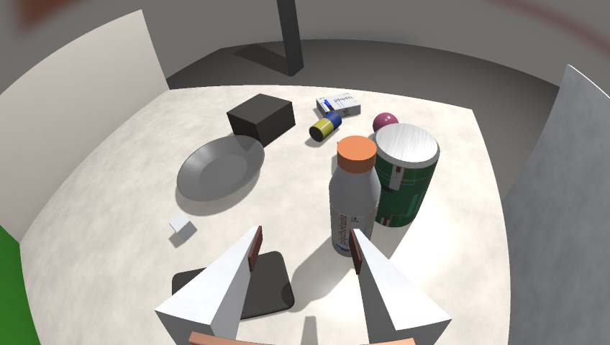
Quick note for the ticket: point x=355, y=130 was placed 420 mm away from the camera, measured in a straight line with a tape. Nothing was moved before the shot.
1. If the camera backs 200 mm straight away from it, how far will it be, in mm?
620 mm
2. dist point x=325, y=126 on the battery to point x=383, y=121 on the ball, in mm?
About 101 mm
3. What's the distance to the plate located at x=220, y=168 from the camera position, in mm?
About 382 mm
